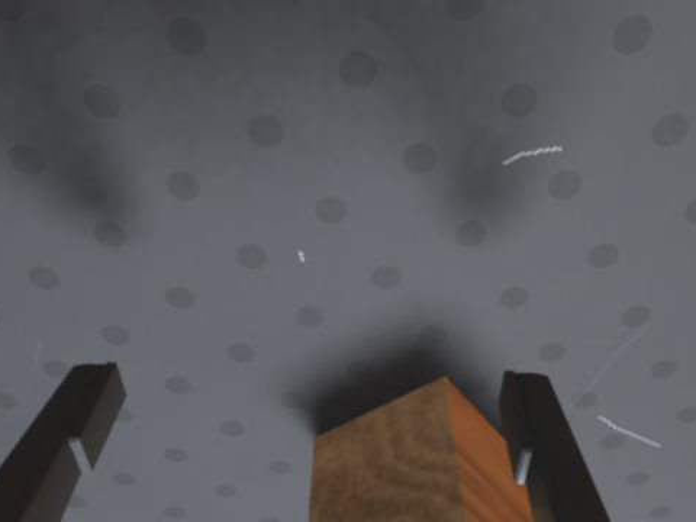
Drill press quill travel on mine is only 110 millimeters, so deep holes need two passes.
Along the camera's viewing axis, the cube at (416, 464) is 129 millimeters out.
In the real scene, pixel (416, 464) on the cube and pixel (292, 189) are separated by 63 millimeters, point to point.
